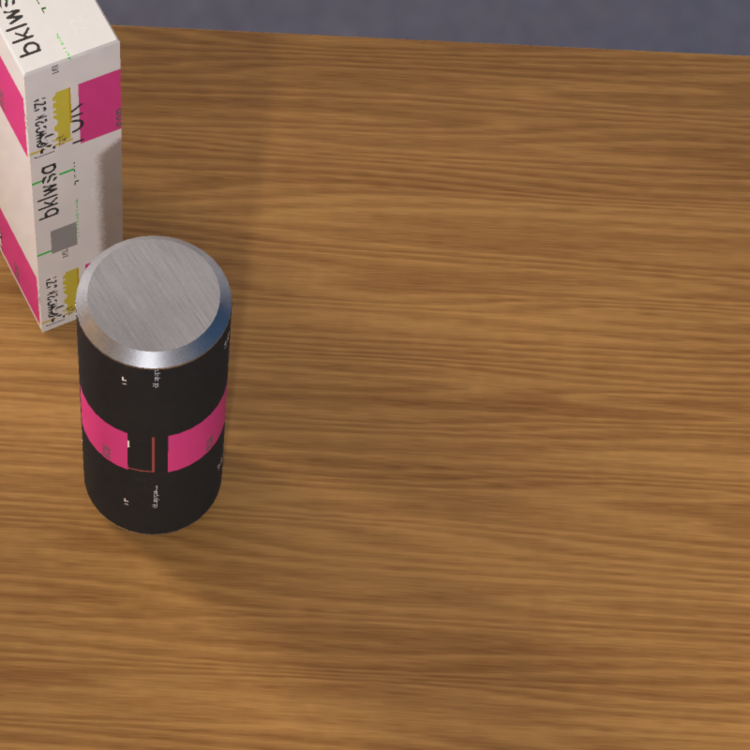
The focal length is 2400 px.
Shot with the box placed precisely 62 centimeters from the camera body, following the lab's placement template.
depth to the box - 62 centimeters
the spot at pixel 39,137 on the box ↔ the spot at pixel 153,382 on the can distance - 7 centimeters
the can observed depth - 59 centimeters
